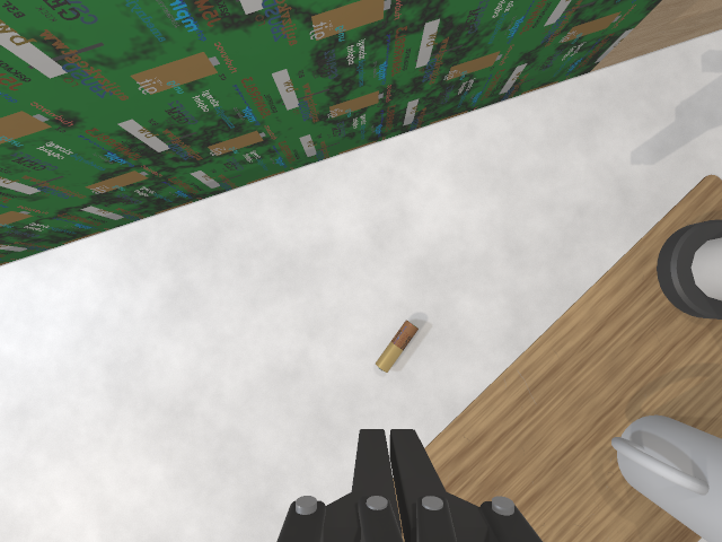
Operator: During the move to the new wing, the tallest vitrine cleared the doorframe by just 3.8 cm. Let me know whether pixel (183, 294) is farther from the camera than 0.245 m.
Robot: Yep.
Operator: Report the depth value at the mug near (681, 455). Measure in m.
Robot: 0.3
